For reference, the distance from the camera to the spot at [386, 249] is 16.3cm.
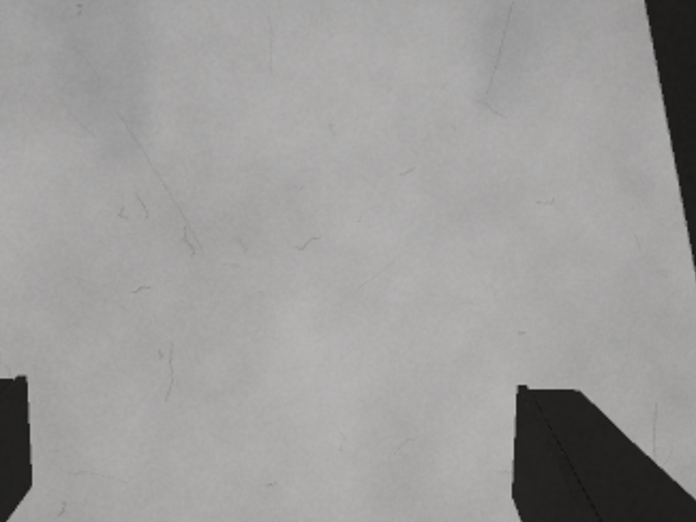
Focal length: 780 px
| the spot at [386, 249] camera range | 16.3cm |
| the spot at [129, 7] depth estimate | 14.6cm |
